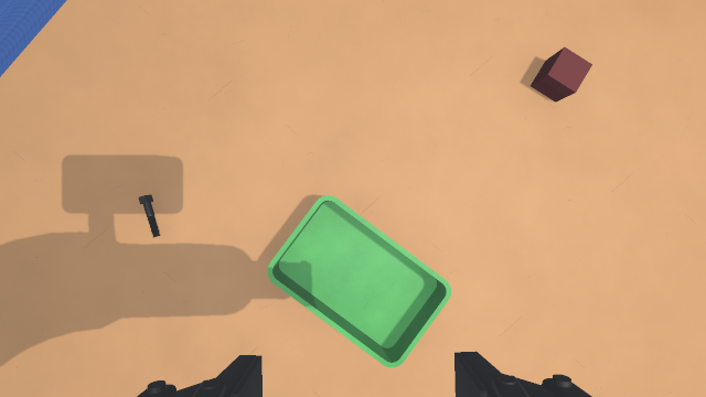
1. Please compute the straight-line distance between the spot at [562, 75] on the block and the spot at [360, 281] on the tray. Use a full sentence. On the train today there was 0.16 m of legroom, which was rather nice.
A straight line from the spot at [562, 75] on the block to the spot at [360, 281] on the tray would be 0.22 m long.
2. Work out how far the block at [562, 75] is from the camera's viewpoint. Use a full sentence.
Measured from the camera, the block at [562, 75] is 0.27 m away.
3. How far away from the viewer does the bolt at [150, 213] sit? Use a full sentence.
The camera sees the bolt at [150, 213] at a depth of 0.28 m.
